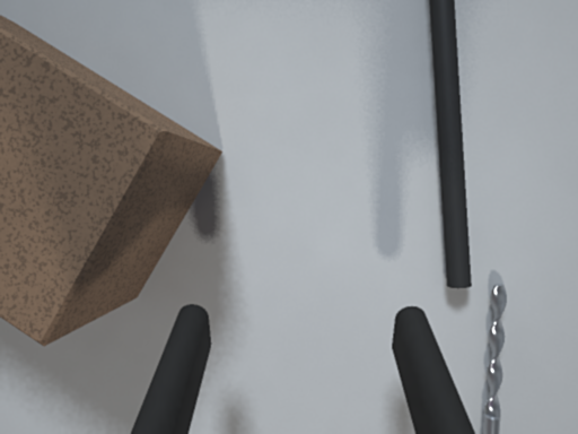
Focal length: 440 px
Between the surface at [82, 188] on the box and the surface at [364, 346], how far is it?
I get 0.087 metres.
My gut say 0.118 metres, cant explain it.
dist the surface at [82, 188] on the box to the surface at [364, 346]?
Estimated: 0.087 metres.
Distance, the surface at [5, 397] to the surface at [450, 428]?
Around 0.14 metres.
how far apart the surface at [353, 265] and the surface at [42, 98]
The distance is about 0.087 metres.
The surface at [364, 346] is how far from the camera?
Maybe 0.13 metres.
